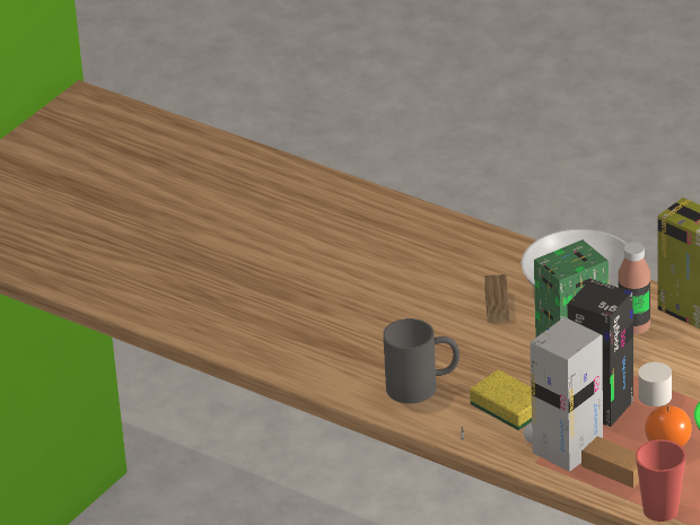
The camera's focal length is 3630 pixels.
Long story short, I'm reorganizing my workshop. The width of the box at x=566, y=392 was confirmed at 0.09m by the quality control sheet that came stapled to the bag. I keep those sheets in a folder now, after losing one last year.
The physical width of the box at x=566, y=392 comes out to 0.09m.
